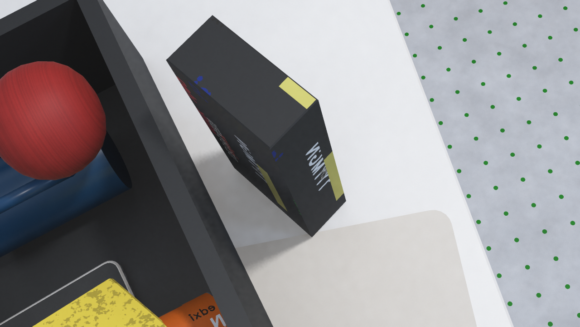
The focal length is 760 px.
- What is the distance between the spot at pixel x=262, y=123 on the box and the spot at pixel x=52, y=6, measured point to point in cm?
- Approx. 21 cm.
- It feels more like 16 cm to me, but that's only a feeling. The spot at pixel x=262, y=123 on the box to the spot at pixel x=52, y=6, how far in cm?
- Approx. 21 cm.
